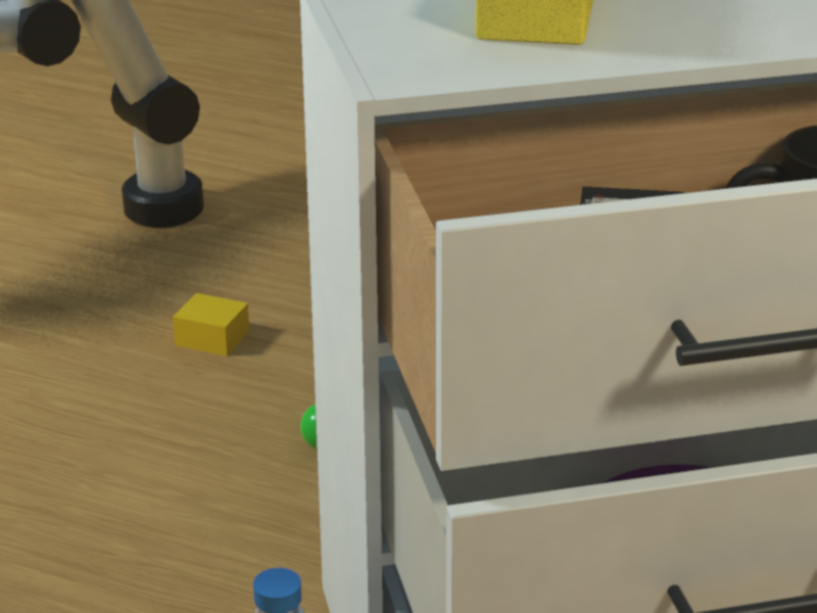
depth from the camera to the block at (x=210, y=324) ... 1.74 m.
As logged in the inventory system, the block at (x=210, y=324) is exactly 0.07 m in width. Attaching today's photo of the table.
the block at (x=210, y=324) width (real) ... 0.07 m.
